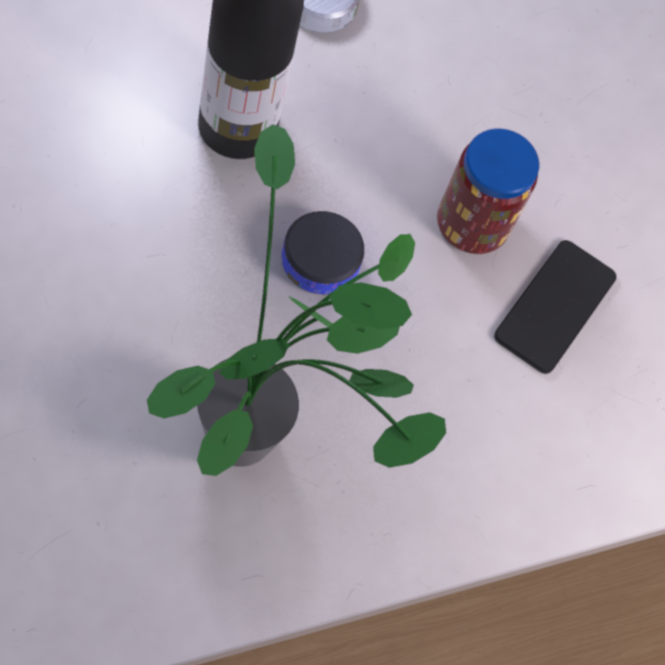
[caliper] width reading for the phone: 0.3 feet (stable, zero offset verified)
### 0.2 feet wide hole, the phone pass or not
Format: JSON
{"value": false}

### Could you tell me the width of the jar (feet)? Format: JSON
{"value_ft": 0.3}

